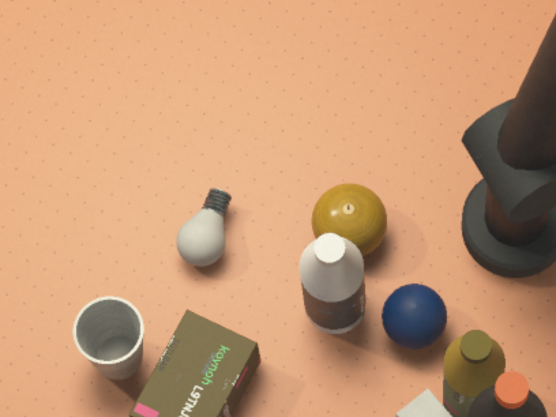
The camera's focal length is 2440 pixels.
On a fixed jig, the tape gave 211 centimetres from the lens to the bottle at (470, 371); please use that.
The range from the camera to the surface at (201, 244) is 227 centimetres.
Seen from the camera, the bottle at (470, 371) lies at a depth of 211 centimetres.
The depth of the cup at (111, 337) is 229 centimetres.
